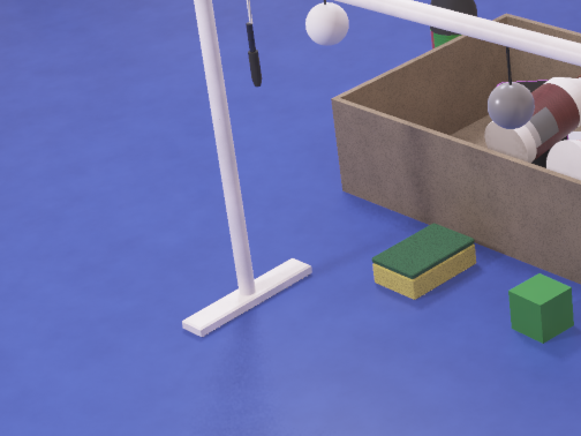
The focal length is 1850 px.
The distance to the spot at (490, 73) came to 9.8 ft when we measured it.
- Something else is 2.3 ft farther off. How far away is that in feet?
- 12.1 ft.
